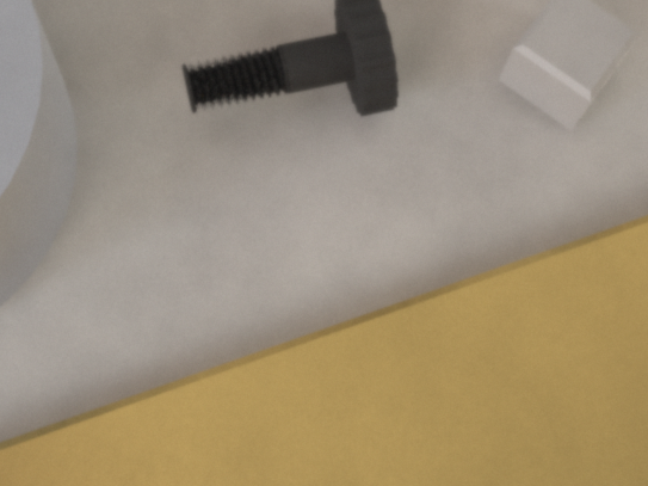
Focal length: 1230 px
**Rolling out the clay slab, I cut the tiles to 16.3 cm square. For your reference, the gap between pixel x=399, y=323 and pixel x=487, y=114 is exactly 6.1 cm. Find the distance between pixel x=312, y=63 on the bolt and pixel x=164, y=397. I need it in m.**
I get 0.082 metres.

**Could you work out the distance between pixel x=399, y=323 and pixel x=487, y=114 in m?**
I'll go with the given 0.061 metres.

